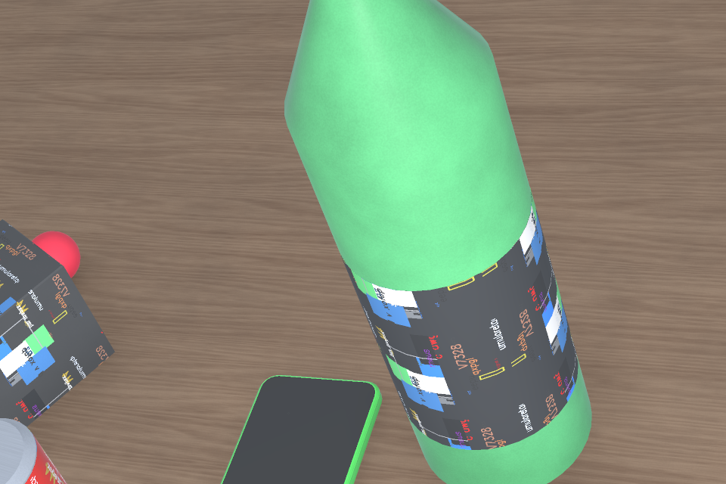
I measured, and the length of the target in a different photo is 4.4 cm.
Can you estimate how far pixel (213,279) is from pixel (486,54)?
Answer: Approx. 34.4 cm
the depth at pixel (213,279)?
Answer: Approx. 94.2 cm
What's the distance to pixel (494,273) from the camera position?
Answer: Approx. 67.8 cm
